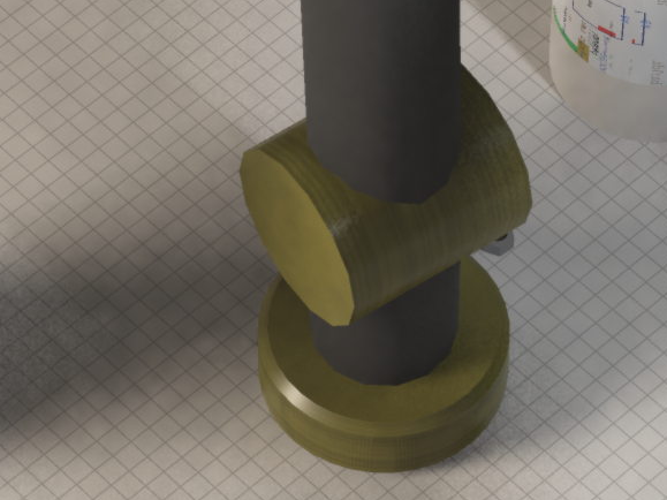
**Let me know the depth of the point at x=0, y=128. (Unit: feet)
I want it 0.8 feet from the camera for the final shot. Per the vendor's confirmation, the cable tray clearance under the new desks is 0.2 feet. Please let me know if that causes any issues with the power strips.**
It's roughly 6.8 feet from the lens.

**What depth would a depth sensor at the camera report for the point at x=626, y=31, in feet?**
Depth: 6.6 feet.

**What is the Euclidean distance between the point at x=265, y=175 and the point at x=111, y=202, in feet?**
Somewhere around 0.6 feet.

